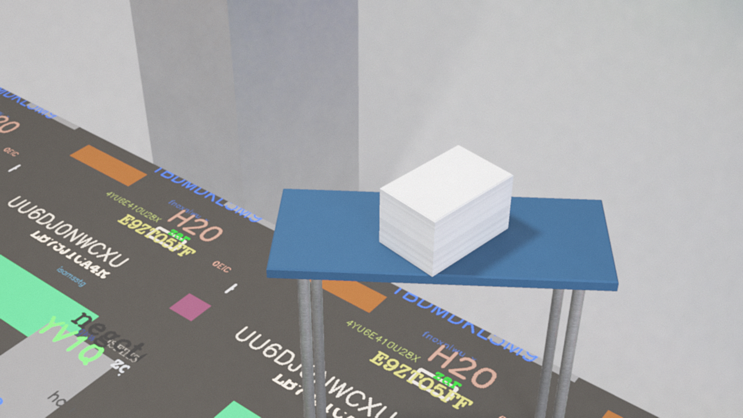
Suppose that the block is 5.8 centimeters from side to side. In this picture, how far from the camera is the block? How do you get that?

True size = 5.8 cm (your figure)
Edge pixels: (419, 166), (472, 249)
Size in the image = √((472 − 419)² + (249 − 166)²) = 98 px
Focal length ≈ 1050 px
Distance = focal length × true size ÷ size in the image = 1050 × 5.8 ÷ 98 = 62.1 cm
